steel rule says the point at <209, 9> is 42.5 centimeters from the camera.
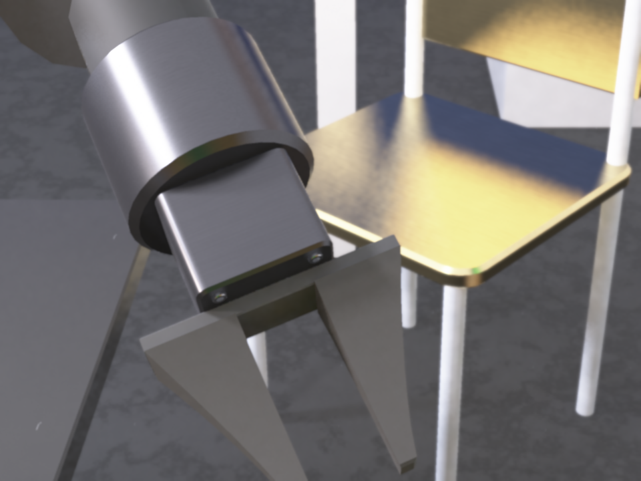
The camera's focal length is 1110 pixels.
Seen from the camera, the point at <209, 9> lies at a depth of 42.5 centimeters.
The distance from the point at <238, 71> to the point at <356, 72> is 280.1 centimeters.
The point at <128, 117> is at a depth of 38.2 centimeters.
